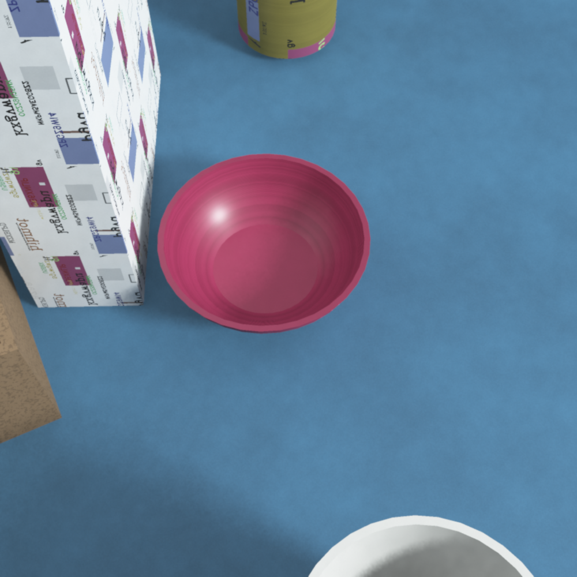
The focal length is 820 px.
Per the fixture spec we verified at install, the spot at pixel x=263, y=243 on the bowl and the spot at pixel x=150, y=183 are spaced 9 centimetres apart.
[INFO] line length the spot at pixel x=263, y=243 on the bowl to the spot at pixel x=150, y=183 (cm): 9
